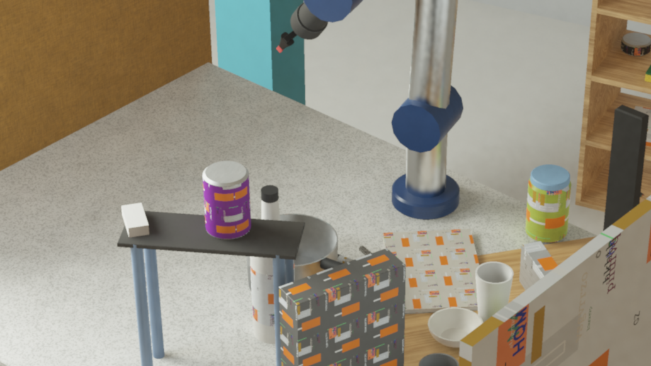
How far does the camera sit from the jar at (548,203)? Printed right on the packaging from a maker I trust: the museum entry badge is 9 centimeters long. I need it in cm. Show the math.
Physical size ≈ 15.0 cm
Edge pixels: (545, 242), (551, 165)
Apparent size = sqrt((551 - 545)^2 + (242 - 165)^2) = 77 px
Focal length ≈ 1770 px
Depth = focal length * physical size / apparent size = 1770 * 15.0 / 77 = 344.8 cm
